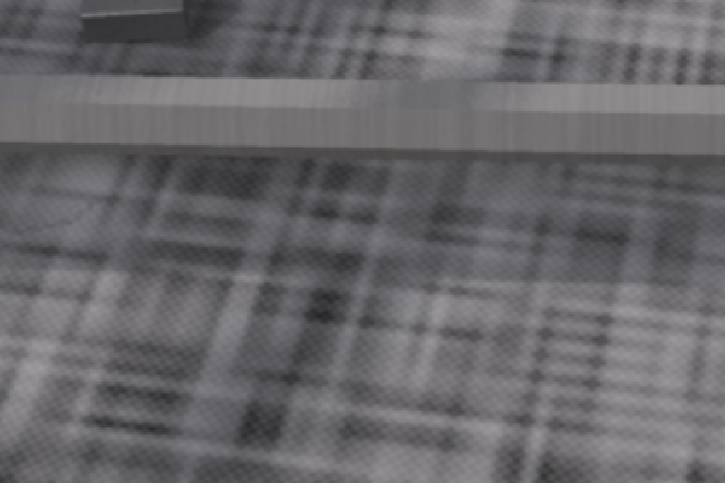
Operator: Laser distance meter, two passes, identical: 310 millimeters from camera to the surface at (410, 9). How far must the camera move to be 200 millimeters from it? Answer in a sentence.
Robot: That would be 110 millimeters.
